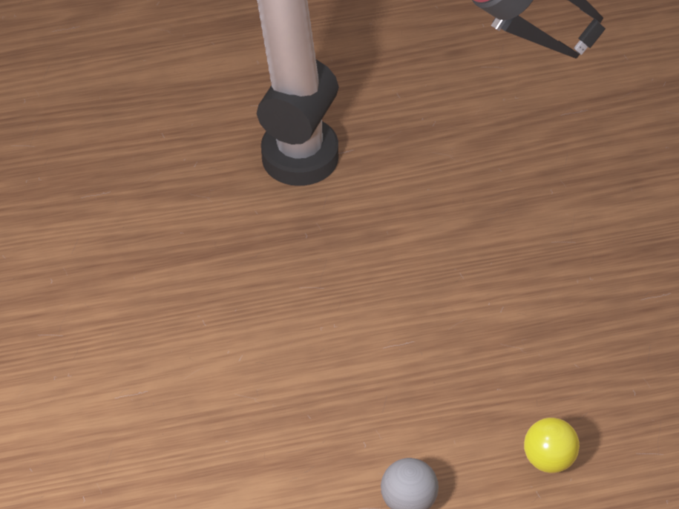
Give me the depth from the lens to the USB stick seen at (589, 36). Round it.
It's 2m away.
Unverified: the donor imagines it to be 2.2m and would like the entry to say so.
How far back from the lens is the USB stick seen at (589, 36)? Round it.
The USB stick seen at (589, 36) sits about 2m away.
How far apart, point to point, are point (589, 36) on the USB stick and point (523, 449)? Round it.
Somewhere around 0.5m.
